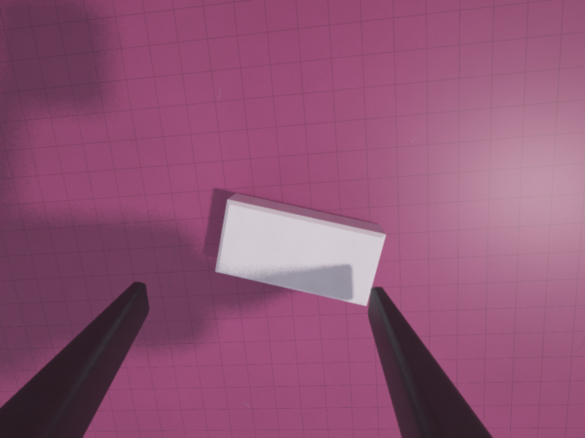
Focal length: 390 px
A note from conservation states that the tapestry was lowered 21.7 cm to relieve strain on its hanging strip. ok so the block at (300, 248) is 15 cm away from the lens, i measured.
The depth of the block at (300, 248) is 15 cm.
